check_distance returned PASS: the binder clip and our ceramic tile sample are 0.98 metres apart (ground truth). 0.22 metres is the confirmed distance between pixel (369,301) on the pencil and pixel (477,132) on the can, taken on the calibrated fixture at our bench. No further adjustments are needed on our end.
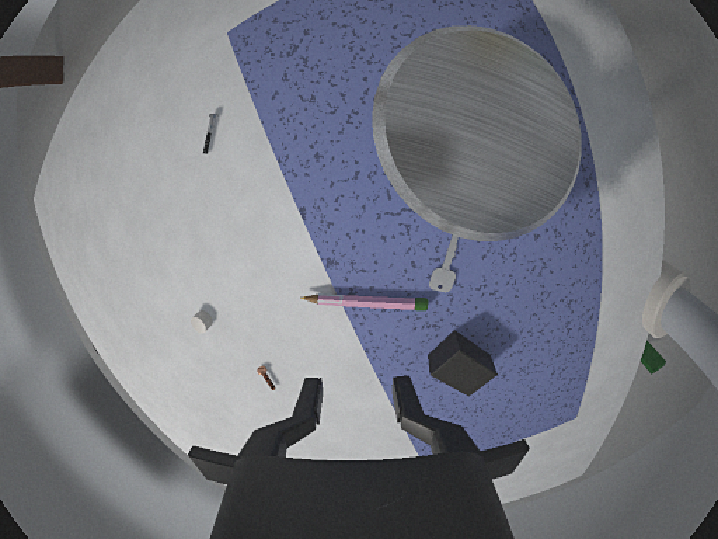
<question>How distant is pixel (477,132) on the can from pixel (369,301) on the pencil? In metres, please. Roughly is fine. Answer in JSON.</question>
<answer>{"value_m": 0.22}</answer>
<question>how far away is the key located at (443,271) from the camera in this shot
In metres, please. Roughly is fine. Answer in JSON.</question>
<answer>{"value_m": 0.27}</answer>
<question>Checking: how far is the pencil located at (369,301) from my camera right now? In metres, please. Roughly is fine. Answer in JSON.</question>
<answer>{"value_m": 0.29}</answer>
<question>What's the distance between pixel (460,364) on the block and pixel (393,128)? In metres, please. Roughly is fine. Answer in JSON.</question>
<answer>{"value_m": 0.26}</answer>
